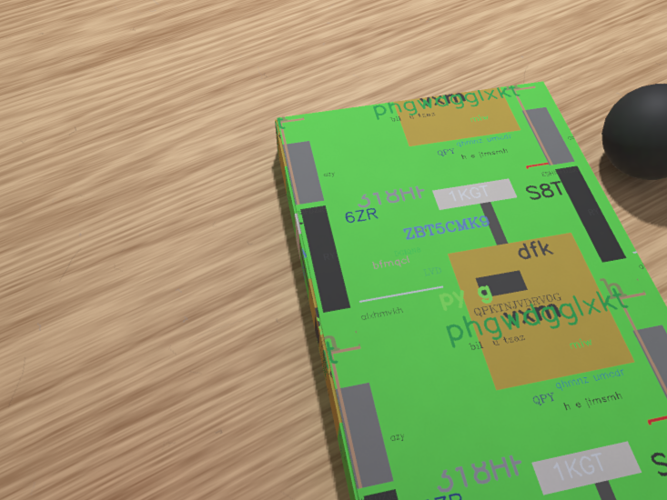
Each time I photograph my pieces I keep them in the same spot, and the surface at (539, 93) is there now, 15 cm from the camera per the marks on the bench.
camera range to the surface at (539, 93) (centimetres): 15
